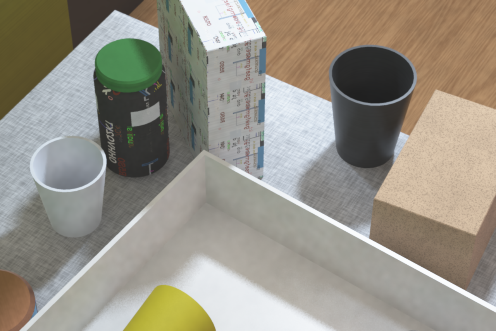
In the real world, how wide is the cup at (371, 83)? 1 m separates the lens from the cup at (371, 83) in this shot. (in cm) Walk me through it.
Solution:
Distance from the camera = 100.0 cm (from the question)
Edges: (330, 93), (404, 117)
Apparent size = √((404 − 330)² + (117 − 93)²) = 78 px
Focal length ≈ 1310 px
Real size = distance from the camera × apparent size ÷ focal length = 100.0 × 78 ÷ 1310 = 6.0 cm
